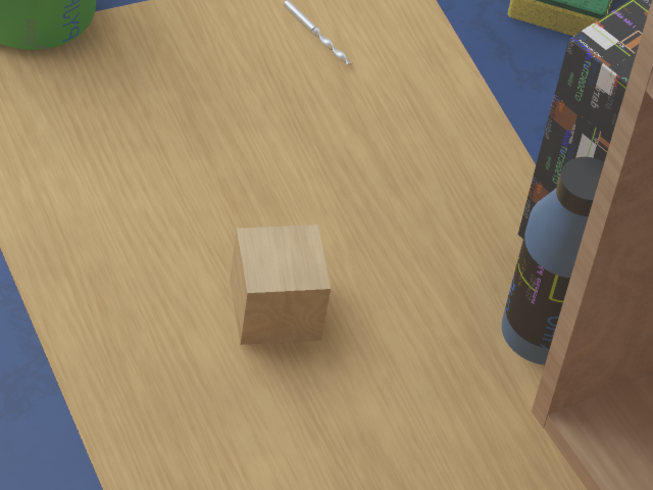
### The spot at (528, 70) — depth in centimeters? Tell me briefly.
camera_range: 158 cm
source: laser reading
158 cm, as you mentioned.

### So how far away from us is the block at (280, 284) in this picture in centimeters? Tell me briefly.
It's 138 cm away.

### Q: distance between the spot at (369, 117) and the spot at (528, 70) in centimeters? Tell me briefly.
11 cm

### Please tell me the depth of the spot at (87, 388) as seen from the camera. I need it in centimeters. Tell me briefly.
That's 138 cm.

